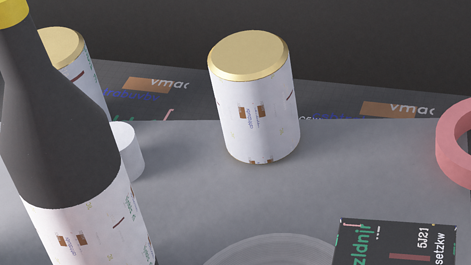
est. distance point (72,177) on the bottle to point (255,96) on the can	0.223 m
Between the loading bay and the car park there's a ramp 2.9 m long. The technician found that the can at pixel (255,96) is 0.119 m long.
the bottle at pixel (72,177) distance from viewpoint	0.526 m
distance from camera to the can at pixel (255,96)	0.696 m
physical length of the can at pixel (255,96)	0.119 m
